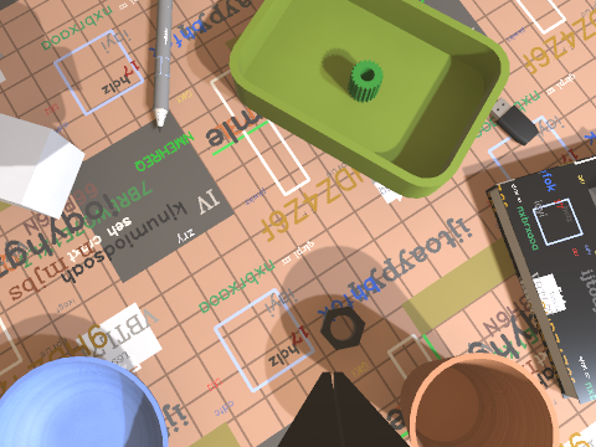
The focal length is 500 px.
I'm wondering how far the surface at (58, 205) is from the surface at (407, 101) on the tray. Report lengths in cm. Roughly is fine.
Approx. 26 cm
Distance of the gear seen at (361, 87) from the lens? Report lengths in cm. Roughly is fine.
Approx. 34 cm
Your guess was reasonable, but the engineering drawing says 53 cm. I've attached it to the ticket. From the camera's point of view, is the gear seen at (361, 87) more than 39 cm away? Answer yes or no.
Yes
